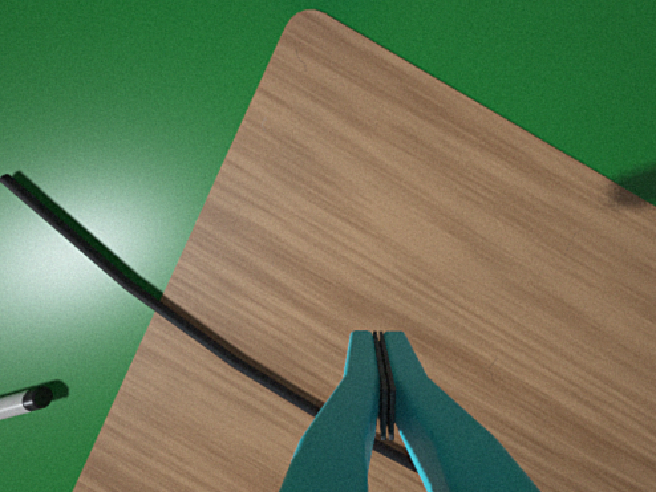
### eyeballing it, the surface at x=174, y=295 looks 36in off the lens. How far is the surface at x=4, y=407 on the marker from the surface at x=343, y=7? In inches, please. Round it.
12

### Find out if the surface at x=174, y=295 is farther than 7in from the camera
Yes

